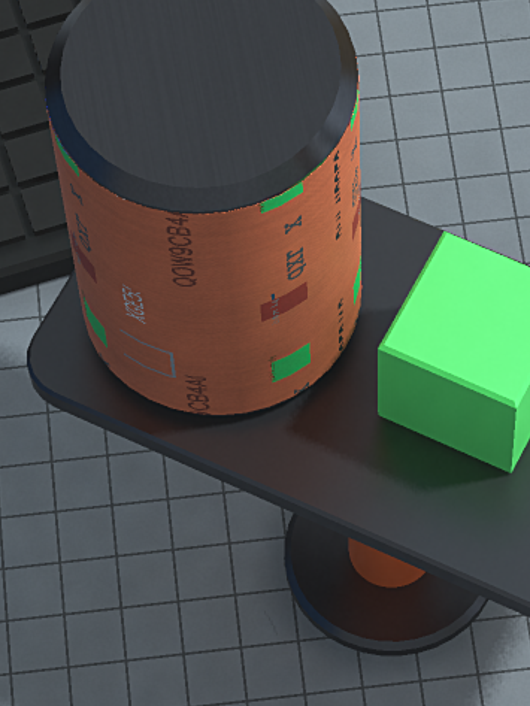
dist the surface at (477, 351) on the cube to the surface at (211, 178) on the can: 0.096 meters.
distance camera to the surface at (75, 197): 0.72 meters.
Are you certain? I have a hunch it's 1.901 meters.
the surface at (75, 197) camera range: 0.72 meters.
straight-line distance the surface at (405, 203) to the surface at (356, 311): 0.172 meters.
